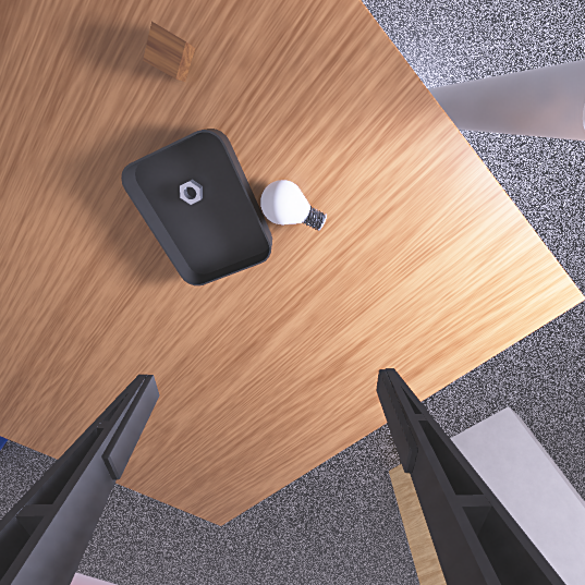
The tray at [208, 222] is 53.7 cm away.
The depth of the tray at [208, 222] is 53.7 cm.
